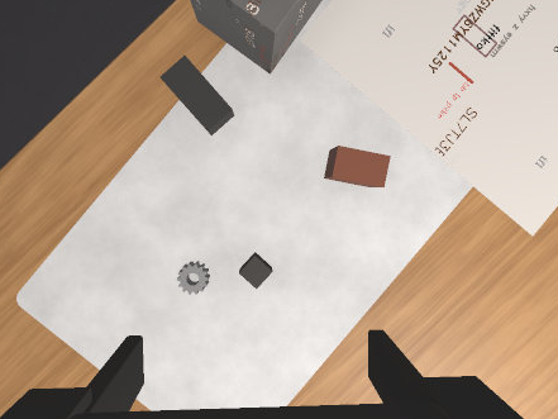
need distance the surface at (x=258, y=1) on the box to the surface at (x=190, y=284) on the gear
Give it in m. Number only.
0.243
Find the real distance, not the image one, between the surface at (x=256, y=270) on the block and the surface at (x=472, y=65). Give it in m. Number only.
0.285
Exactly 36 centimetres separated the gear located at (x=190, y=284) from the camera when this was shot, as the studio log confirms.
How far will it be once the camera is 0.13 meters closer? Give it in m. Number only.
0.23
